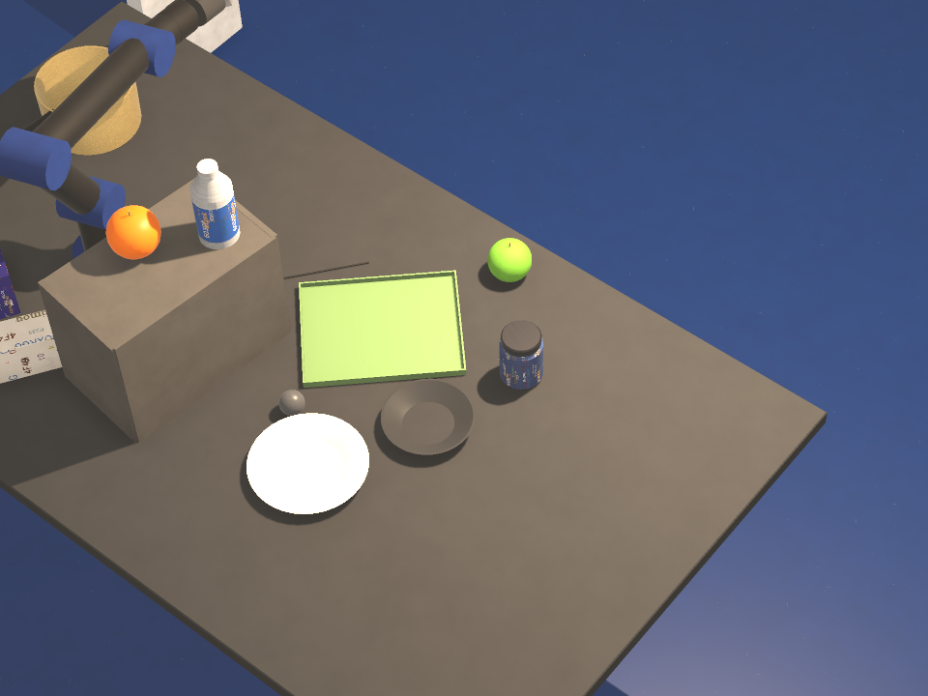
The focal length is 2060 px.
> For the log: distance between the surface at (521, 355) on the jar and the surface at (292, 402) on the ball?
0.36 m
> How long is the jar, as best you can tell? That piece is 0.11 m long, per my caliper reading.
0.11 m
